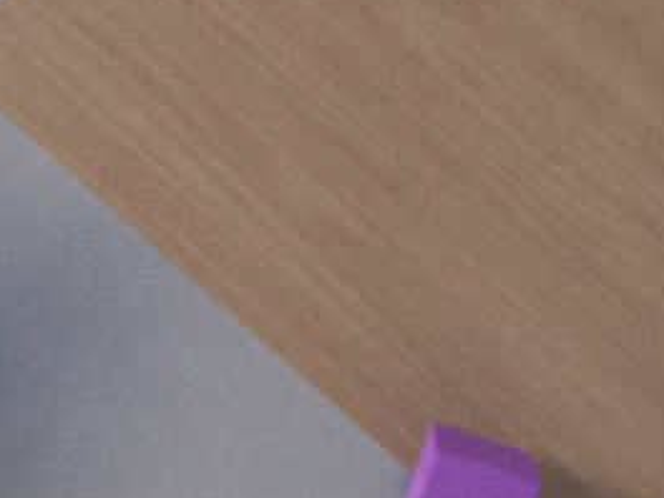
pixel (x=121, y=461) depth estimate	379 mm.
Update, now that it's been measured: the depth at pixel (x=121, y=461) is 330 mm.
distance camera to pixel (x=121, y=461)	330 mm.
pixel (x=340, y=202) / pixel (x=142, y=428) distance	94 mm.
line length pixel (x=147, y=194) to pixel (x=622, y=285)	150 mm.
